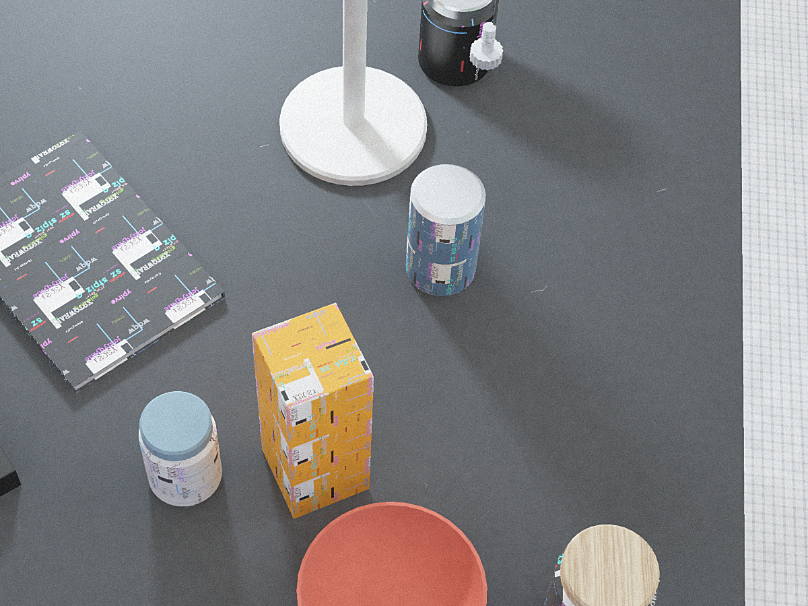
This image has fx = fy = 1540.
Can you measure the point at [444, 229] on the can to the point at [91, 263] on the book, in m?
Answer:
0.34 metres
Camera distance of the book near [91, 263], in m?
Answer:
1.42 metres
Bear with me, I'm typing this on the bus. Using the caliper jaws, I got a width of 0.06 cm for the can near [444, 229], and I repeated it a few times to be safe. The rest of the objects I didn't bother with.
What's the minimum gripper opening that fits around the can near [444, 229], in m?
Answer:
0.06 cm can't be right. It looks like about 0.06 metres.
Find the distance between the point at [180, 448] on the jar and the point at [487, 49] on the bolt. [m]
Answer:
0.44 metres
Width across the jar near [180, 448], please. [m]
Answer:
0.06 metres
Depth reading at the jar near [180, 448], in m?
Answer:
1.22 metres
